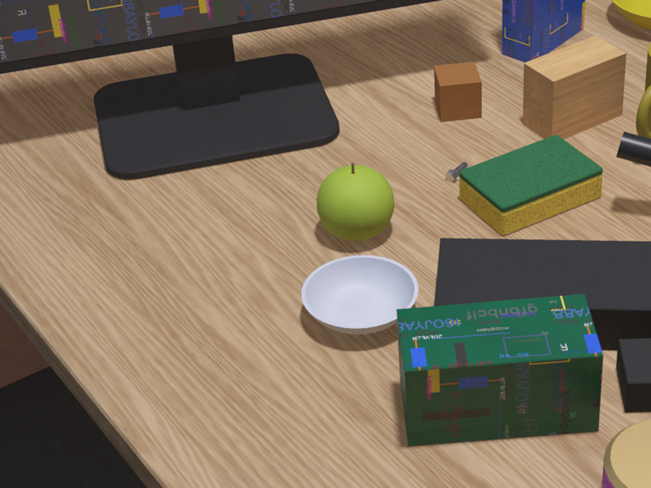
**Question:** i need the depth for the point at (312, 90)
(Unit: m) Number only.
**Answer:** 1.366

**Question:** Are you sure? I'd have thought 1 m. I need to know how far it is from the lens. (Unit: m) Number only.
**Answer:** 1.366

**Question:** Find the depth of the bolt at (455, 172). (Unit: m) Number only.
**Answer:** 1.237

